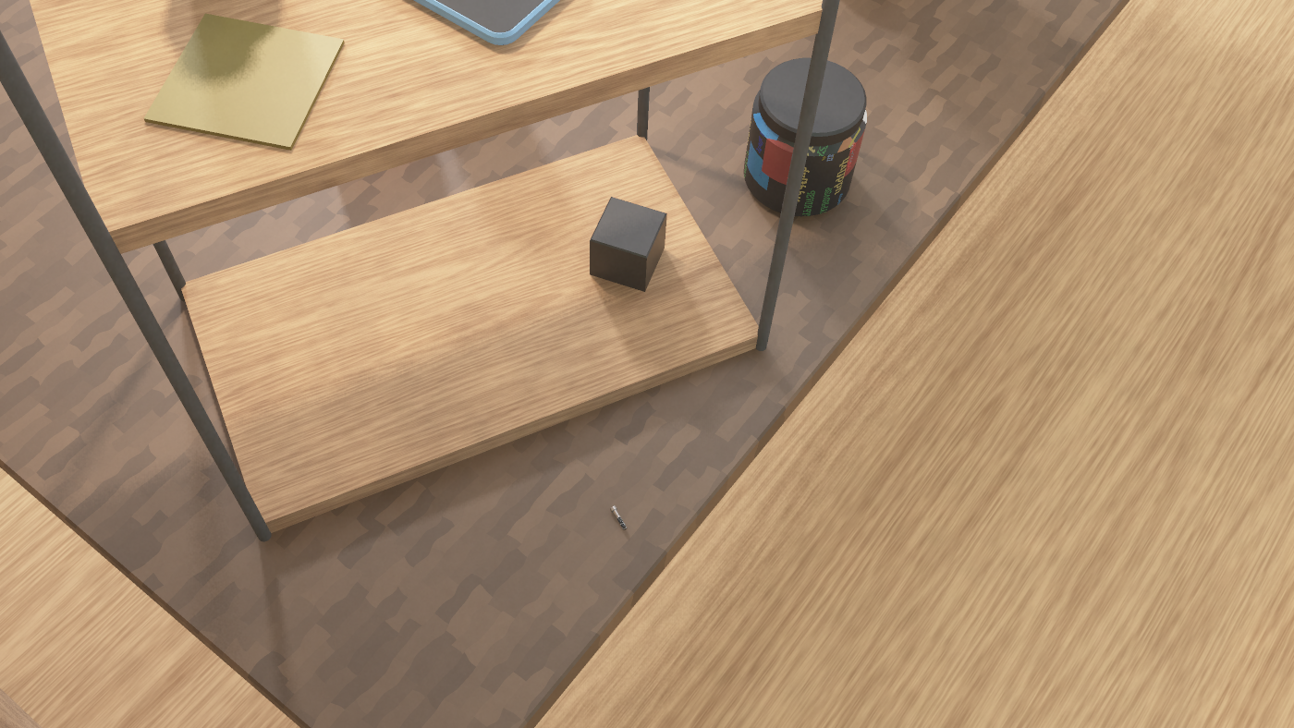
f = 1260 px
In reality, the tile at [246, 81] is 76 mm wide.
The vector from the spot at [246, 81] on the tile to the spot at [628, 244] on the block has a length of 357 mm.
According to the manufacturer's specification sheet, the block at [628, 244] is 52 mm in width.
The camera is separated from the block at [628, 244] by 919 mm.
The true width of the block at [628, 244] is 52 mm.
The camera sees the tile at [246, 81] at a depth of 621 mm.
